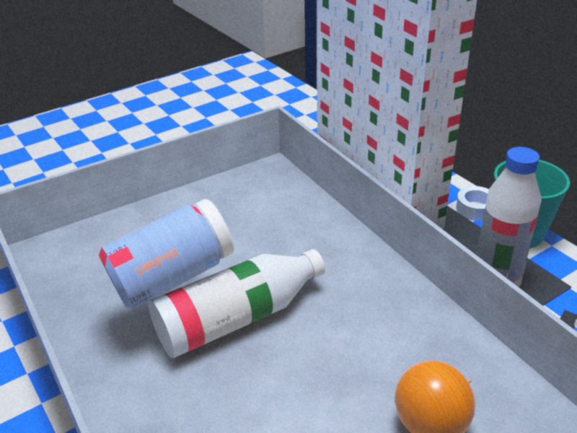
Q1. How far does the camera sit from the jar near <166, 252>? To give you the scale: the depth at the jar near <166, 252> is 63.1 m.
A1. Roughly 63.1 cm. The 63.1 m figure must have the wrong number or unit.

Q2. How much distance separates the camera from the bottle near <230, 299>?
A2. 65.7 cm, roughly.

